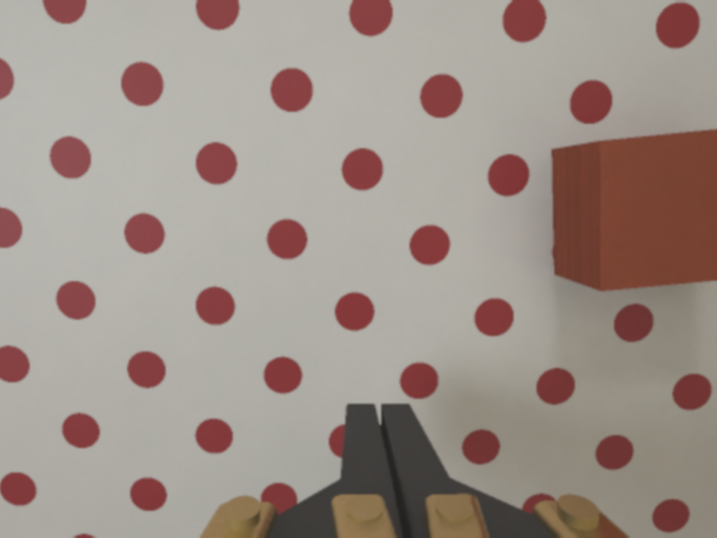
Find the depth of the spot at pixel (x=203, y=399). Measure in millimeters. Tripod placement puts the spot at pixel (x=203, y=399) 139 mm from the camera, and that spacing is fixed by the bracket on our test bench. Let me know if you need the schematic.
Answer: The answer is 139 mm.
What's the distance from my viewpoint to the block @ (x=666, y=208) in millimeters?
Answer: That's 117 mm.
